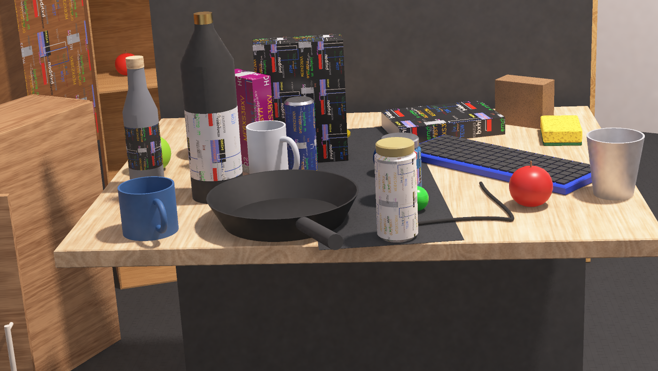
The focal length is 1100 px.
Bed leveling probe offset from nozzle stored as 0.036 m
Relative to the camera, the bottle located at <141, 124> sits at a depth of 1.88 m.
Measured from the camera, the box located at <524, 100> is 2.17 m away.
